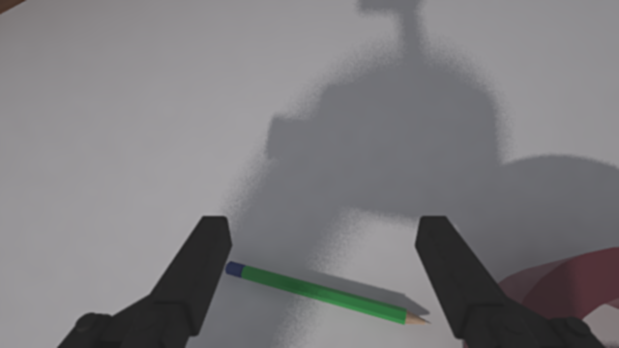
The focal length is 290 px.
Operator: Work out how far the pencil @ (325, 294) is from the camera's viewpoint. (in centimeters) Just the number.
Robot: 15.3
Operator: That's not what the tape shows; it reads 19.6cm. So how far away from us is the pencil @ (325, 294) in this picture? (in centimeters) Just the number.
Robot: 19.6
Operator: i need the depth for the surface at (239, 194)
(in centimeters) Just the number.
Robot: 25.3
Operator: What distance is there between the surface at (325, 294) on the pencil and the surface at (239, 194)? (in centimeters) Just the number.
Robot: 11.2
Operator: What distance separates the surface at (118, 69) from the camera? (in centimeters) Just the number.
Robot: 36.4
